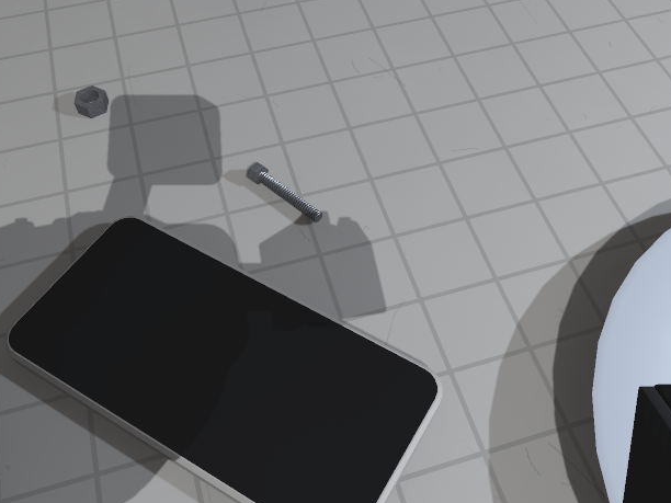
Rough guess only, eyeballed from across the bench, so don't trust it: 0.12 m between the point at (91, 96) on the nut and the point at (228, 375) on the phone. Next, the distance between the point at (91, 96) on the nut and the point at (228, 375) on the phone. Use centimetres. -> 16.2
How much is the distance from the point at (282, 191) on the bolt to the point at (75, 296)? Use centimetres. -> 9
